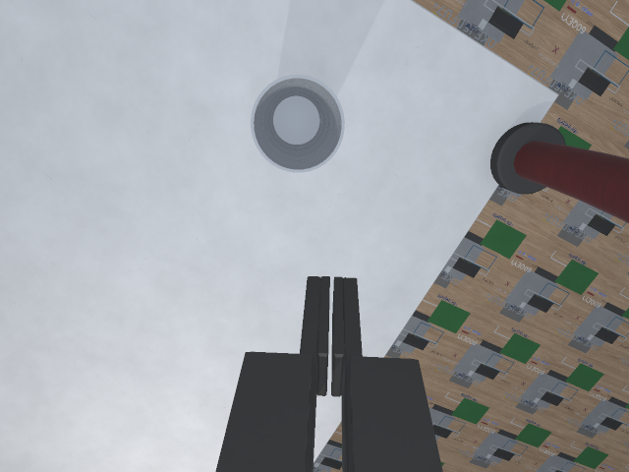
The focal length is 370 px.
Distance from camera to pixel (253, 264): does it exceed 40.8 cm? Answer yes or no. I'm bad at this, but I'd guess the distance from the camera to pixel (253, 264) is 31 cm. Yes.
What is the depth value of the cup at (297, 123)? 44.9 cm.
